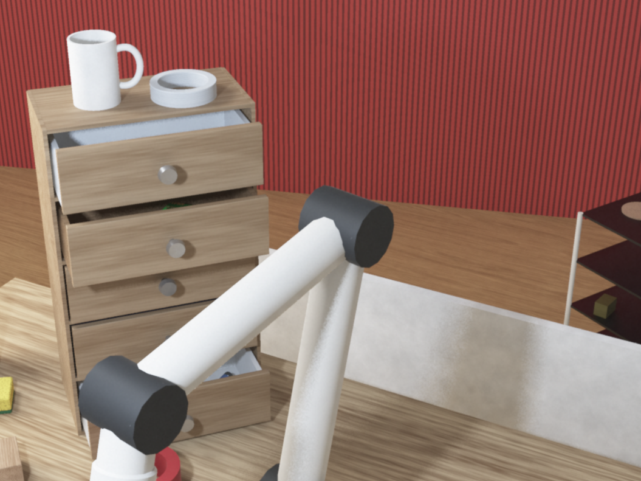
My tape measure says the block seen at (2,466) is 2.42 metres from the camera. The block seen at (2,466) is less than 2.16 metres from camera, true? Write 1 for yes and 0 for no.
0
